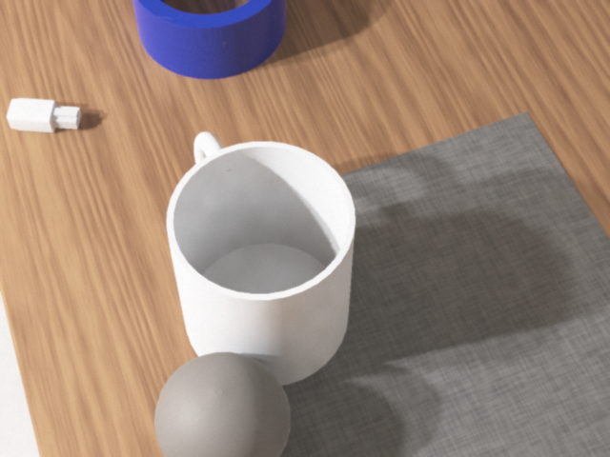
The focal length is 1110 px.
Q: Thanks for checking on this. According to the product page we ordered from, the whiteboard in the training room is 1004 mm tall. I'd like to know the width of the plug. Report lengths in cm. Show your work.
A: Distance ≈ 67.6 cm
Edge pixels: (43, 132), (45, 100)
Apparent span = sqrt((45 - 43)^2 + (132 - 100)^2) = 32 px
Real span = distance * apparent span / focal length = 67.6 * 32 / 1110 = 1.9 cm
